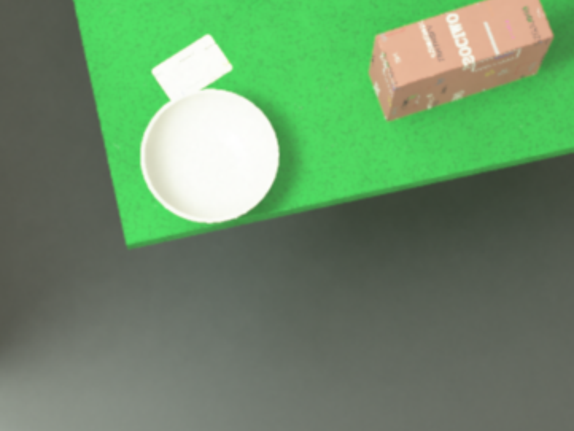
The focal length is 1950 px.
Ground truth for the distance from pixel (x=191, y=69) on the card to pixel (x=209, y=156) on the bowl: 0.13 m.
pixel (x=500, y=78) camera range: 2.68 m
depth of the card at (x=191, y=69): 2.71 m
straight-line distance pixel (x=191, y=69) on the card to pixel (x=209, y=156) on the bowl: 0.13 m
